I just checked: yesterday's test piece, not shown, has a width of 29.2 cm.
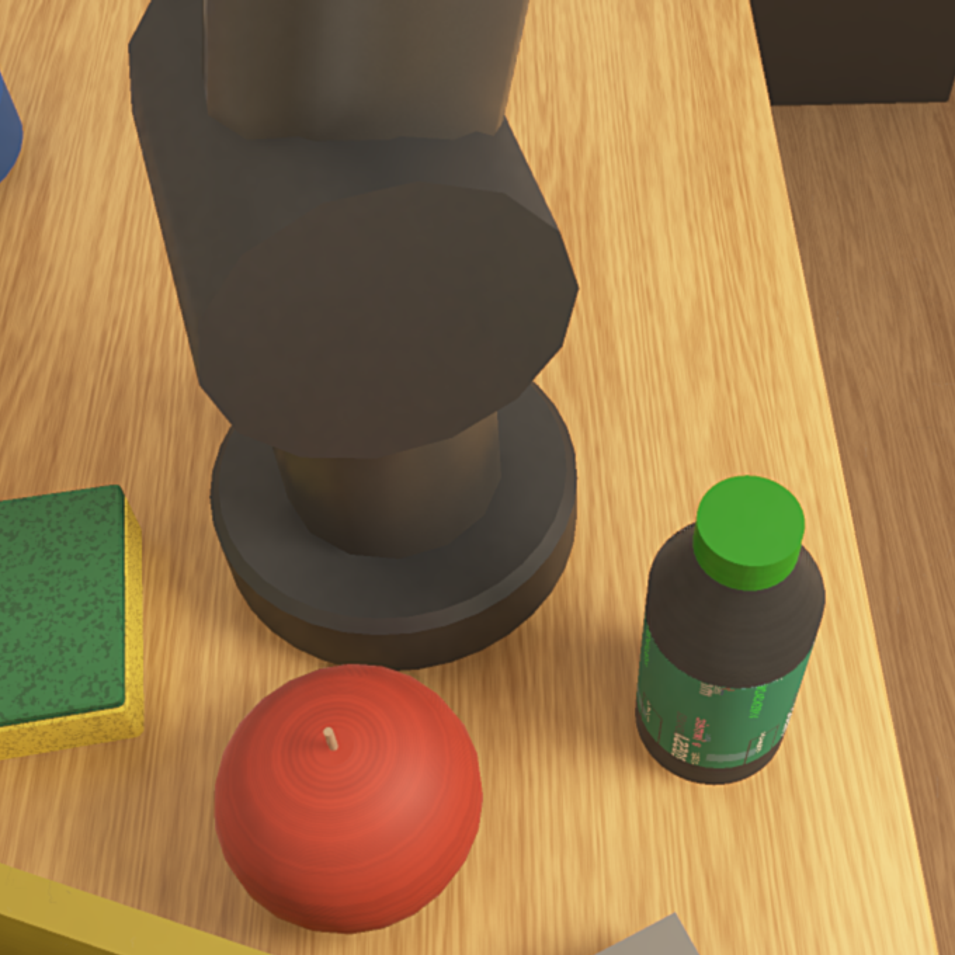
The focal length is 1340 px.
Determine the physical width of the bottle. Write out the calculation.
Distance ≈ 39.2 cm
Edge pixels: (645, 604), (810, 655)
Apparent span = √((810 − 645)² + (655 − 604)²) = 173 px
Actual span = distance × apparent span / focal length = 39.2 × 173 / 1340 = 5.1 cm
